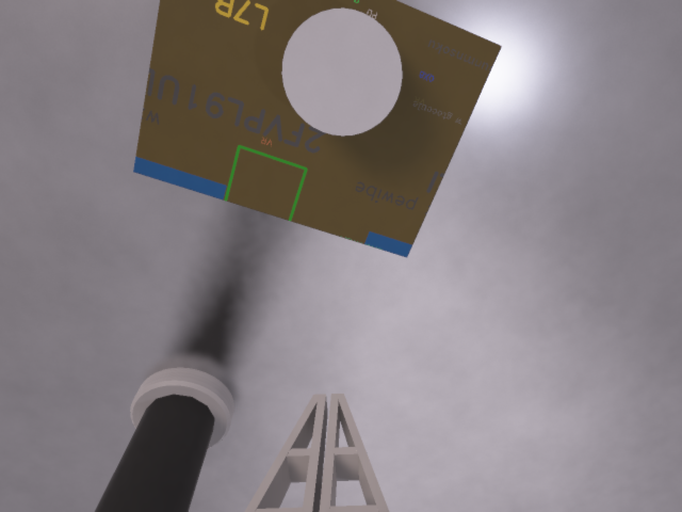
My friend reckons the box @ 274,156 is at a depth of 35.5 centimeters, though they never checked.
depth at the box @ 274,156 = 28.7 centimeters.
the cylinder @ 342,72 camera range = 22.7 centimeters.
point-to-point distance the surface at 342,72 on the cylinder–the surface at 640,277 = 33.2 centimeters.
